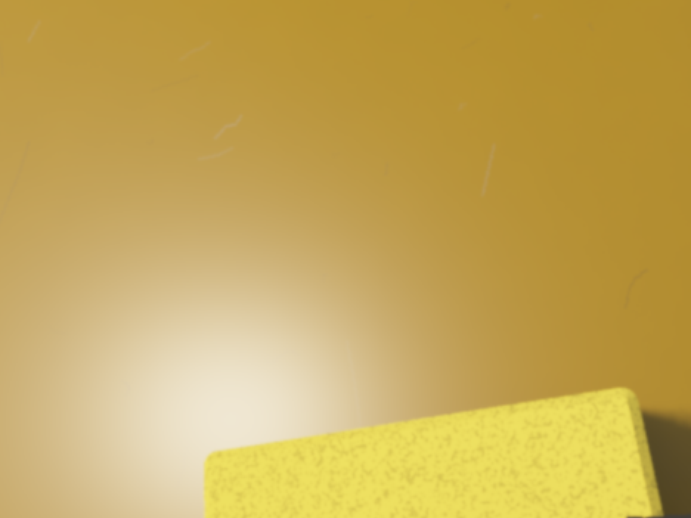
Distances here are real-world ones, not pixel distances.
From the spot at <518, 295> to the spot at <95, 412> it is 0.116 m.
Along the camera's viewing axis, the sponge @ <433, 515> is 0.137 m out.
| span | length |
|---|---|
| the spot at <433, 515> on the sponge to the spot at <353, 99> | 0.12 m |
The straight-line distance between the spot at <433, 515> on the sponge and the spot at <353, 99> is 0.12 m.
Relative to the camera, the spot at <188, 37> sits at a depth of 0.239 m.
